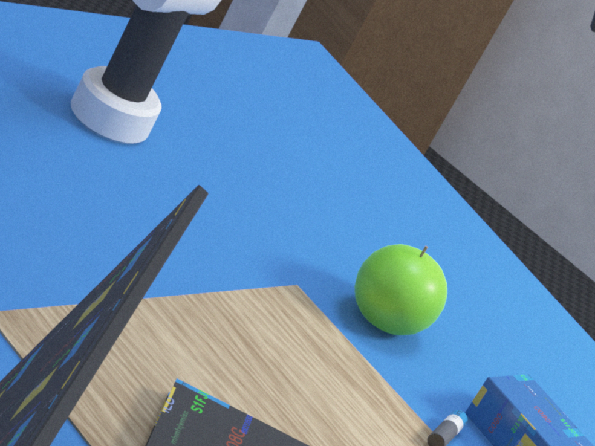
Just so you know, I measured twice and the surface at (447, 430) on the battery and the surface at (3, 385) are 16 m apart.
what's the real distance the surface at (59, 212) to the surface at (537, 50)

around 107.6 inches

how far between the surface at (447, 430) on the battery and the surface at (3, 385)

Roughly 15.6 inches. The 16 m figure must have the wrong number or unit.

